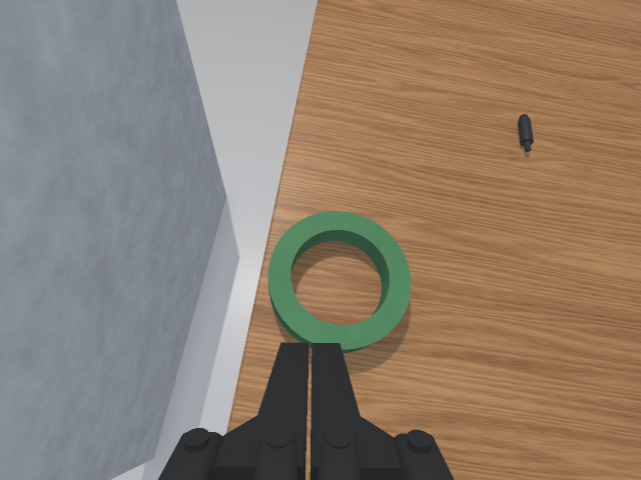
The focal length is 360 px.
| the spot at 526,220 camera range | 13.4 in. |
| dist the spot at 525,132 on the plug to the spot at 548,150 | 1.4 in. |
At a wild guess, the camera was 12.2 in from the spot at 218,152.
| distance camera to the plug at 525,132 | 14.6 in. |
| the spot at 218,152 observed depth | 53.4 in. |
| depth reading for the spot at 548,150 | 14.9 in. |
